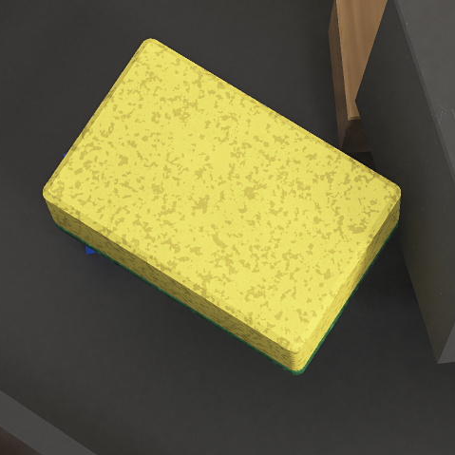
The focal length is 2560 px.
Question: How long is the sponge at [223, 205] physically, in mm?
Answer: 97 millimeters.

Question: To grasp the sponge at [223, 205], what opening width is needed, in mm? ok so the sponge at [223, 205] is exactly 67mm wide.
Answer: 67 millimeters.

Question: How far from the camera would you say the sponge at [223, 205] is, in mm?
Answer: 772 millimeters.

